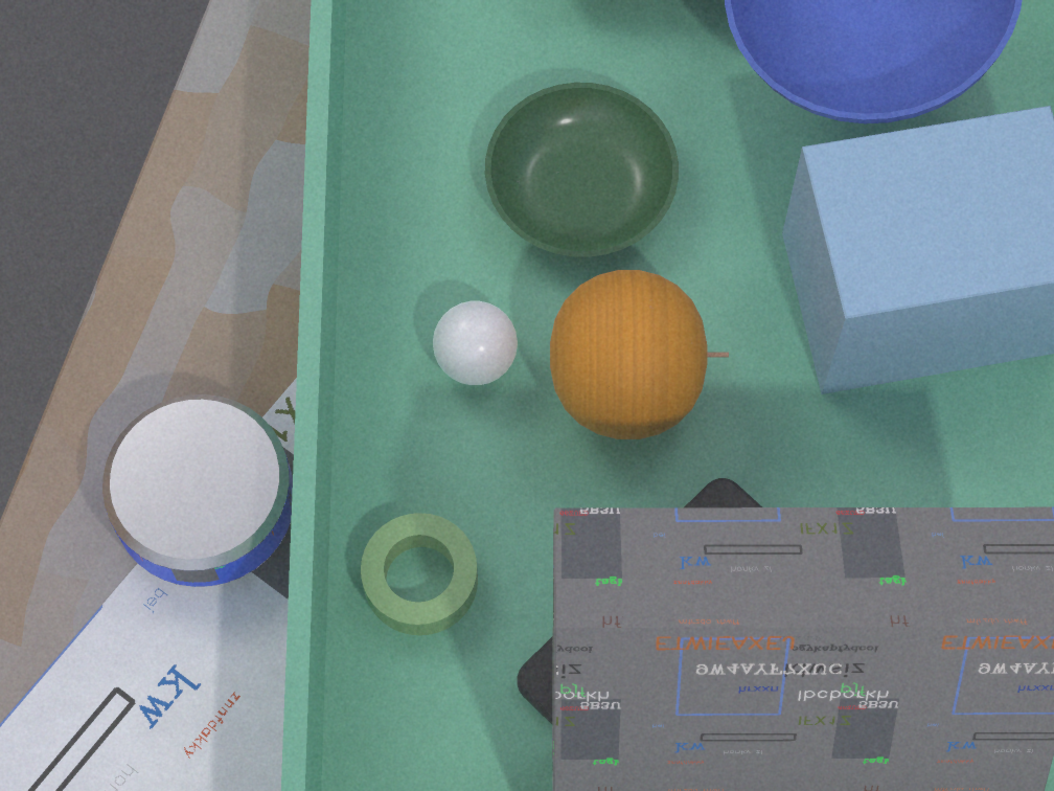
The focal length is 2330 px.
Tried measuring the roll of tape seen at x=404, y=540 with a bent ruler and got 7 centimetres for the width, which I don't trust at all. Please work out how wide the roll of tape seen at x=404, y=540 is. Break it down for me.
Distance from the camera ≈ 106.2 cm
Edge pixels: (361, 573), (477, 573)
Apparent span = 477 - 361 = 116 px
Actual span = distance from the camera * apparent span / focal length = 106.2 * 116 / 2330 = 5.3 cm
